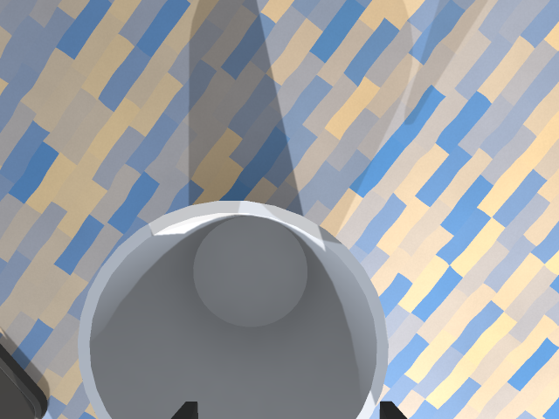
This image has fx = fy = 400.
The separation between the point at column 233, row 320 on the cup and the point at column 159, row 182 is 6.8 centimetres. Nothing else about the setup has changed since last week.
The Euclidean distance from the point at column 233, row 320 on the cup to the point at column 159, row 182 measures 6.8 centimetres.
